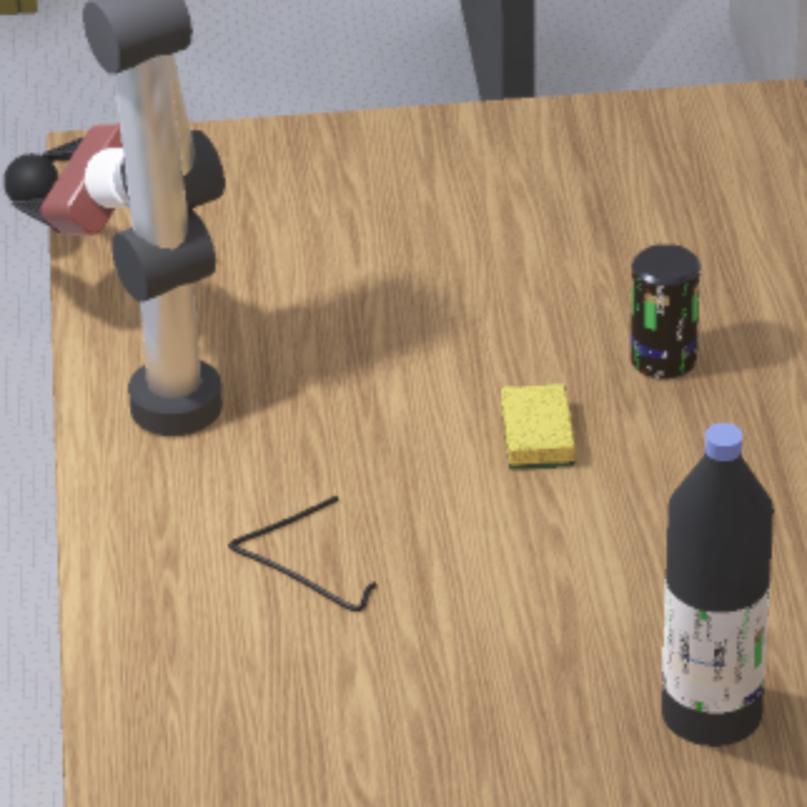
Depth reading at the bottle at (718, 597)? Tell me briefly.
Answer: It's about 9.4 ft away.
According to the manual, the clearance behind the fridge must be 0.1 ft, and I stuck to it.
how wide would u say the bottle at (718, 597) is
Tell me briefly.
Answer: 0.3 ft or so.
